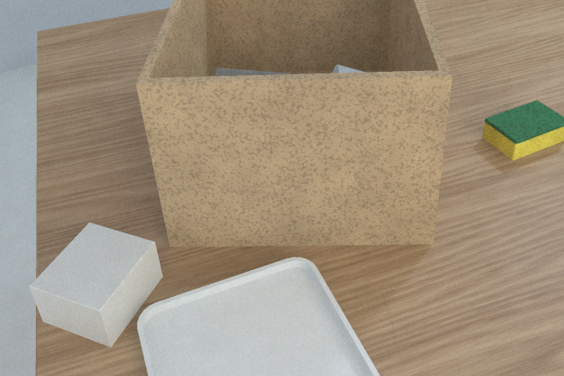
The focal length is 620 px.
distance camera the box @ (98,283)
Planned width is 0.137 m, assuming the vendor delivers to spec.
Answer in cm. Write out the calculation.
Real size ≈ 9.9 cm
Endpoints: (60, 253), (138, 310)
Apparent size = √((138 − 60)² + (310 − 253)²) = 97 px
Distance from the camera = focal length × real size ÷ apparent size = 620 × 9.9 ÷ 97 = 63.3 cm
